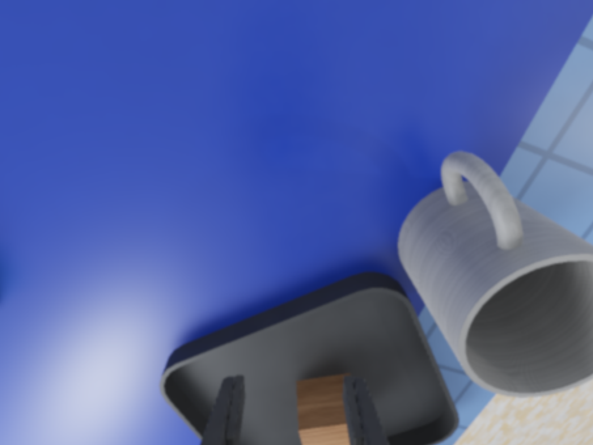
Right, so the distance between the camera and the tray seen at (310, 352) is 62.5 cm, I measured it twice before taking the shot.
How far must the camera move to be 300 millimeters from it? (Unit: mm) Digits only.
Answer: 325
